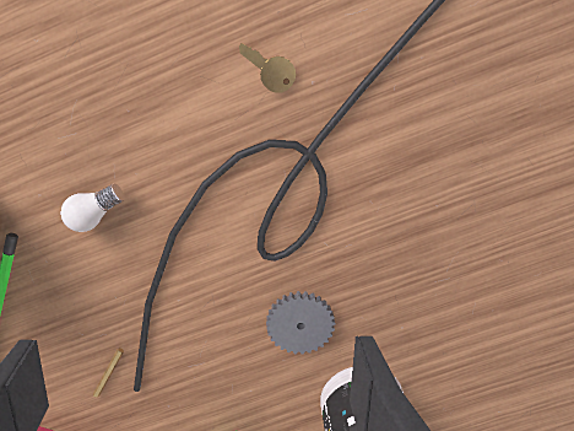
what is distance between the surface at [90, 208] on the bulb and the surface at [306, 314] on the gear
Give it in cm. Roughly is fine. 17
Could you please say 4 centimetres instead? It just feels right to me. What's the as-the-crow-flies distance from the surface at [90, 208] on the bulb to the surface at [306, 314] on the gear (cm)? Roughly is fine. 17
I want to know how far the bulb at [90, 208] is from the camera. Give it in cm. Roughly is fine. 33
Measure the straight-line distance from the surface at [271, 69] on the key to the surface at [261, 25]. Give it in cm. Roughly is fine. 3
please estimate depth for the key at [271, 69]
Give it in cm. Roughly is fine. 32
